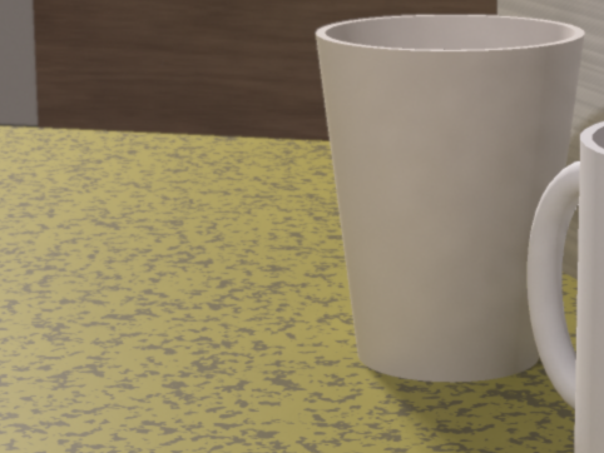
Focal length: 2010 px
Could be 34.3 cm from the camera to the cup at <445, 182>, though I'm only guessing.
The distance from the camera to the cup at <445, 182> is 64.4 cm.
